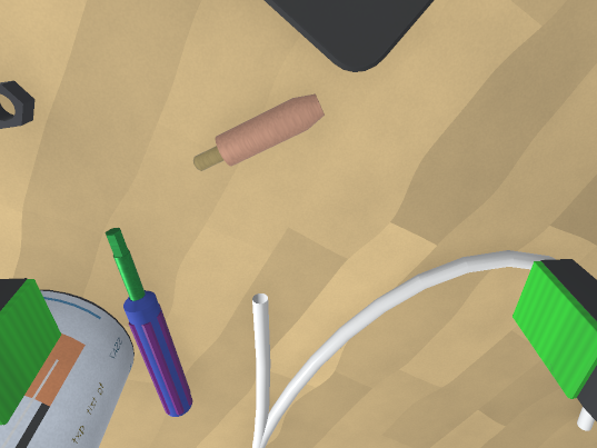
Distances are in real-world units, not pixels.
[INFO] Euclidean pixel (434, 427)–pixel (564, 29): 8.1 in
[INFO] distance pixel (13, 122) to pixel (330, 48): 4 in
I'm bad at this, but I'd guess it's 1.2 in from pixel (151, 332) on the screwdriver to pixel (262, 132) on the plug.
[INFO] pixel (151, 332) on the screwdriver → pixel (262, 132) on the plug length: 3.8 in
